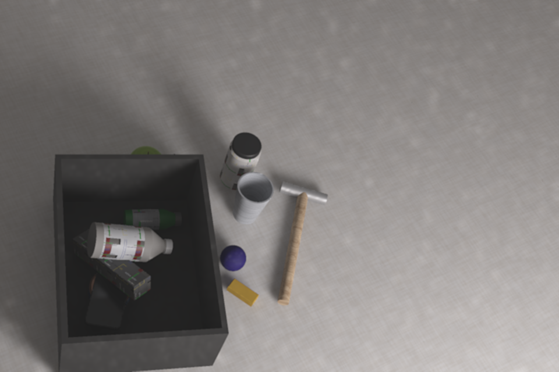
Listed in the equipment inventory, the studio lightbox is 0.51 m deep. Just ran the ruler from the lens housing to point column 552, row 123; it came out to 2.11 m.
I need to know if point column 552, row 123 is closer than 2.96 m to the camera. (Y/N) Y.
